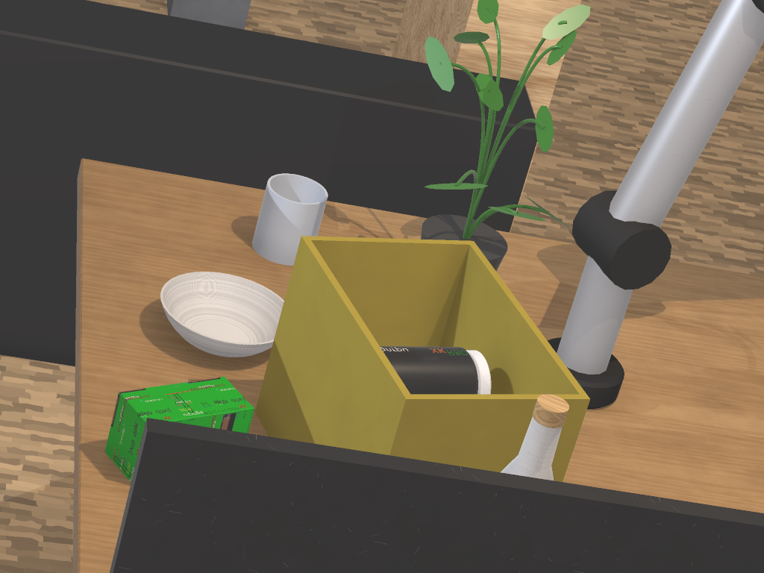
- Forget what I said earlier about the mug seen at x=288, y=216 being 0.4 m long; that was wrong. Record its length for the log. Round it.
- Around 0.1 m, longest side.
